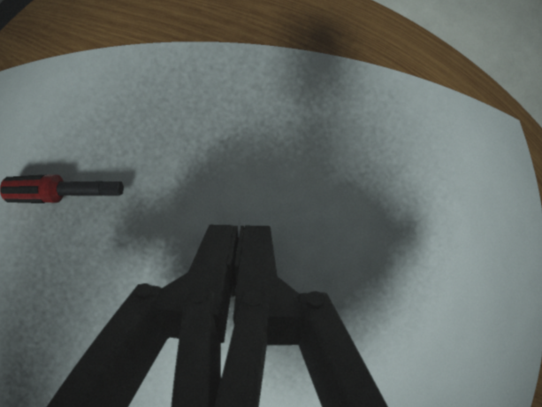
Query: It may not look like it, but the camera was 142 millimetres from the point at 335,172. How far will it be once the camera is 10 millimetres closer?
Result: Going by the figure you gave, it's 132 millimetres.
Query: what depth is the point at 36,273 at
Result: That's 112 millimetres.
